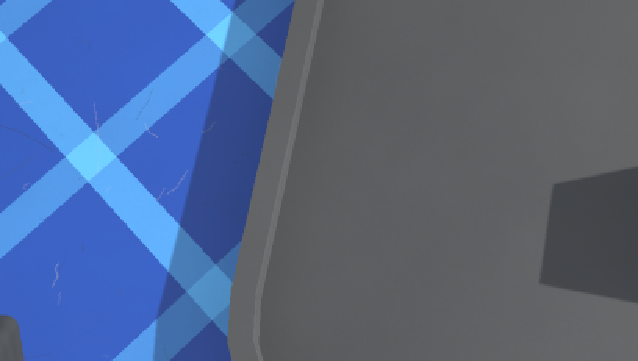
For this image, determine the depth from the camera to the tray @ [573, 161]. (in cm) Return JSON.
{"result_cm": 24.4}
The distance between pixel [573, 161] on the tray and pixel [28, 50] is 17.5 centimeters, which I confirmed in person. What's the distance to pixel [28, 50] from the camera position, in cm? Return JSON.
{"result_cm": 27.3}
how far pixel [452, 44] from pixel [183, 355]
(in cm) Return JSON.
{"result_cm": 12.3}
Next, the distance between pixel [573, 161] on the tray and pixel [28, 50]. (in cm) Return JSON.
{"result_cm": 17.5}
